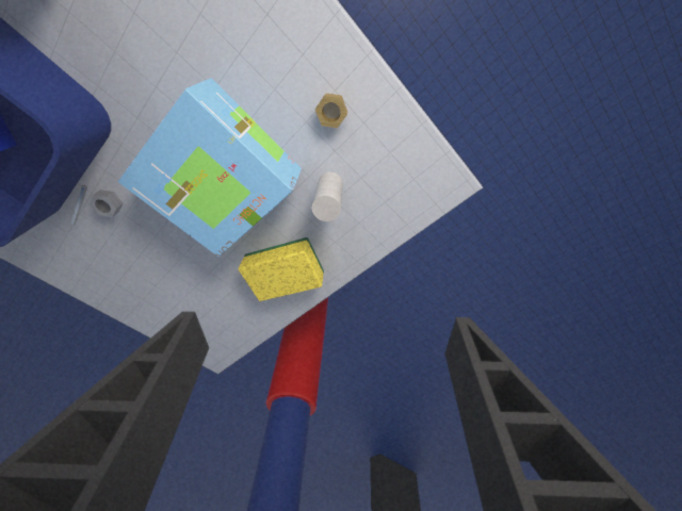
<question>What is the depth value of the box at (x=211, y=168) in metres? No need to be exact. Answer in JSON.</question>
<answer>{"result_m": 0.29}</answer>
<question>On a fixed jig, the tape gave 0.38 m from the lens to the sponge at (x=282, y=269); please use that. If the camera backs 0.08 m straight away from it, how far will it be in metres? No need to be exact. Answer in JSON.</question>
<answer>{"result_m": 0.46}</answer>
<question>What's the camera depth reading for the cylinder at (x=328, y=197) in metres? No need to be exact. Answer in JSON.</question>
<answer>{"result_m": 0.3}</answer>
